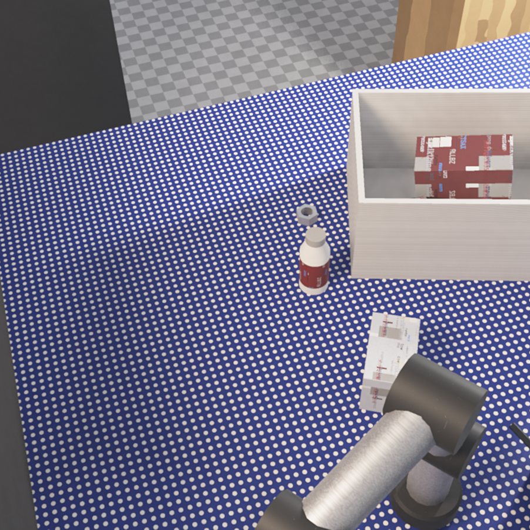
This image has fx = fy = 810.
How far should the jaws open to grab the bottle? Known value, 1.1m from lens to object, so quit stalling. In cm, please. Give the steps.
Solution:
Depth = 110.0 cm, as given
Edge pixels: (300, 260), (329, 261)
Size in the image = sqrt((329 - 300)**2 + (261 - 260)**2) = 29 px
True size = depth * size in the image / focal length = 110.0 * 29 / 810 = 3.9 cm
